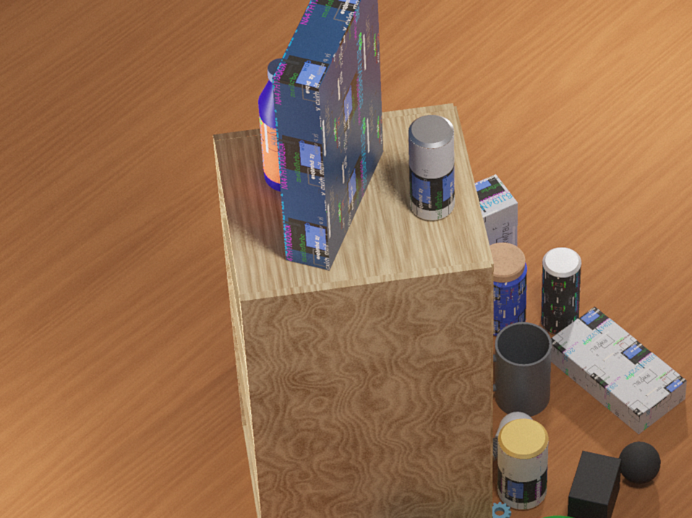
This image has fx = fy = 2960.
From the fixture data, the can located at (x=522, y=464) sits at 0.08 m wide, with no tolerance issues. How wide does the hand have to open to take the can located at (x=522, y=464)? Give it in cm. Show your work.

Actual size = 8.0 cm, as given
No estimate is needed, so the answer is 8.0 cm.
